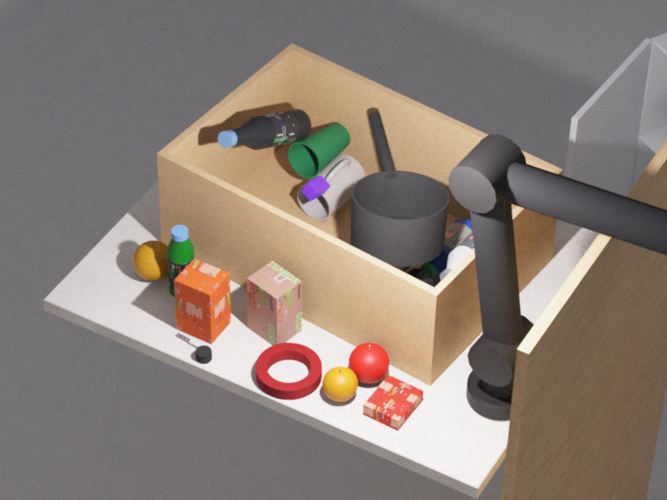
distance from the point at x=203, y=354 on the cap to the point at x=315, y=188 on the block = 0.4 m
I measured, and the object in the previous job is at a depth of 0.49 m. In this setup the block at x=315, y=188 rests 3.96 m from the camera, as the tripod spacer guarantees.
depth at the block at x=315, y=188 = 3.96 m
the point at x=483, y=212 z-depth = 3.42 m
